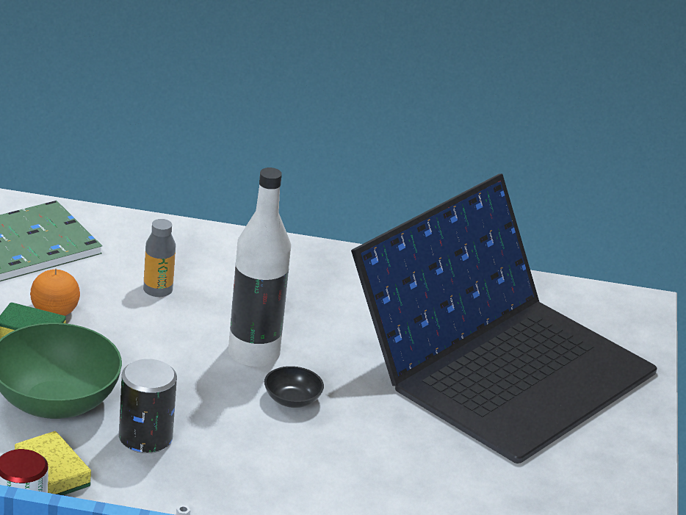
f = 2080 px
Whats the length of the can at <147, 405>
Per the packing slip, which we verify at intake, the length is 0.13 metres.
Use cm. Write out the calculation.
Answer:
Real size = 13.0 cm, as given
So the length is 13.0 cm.
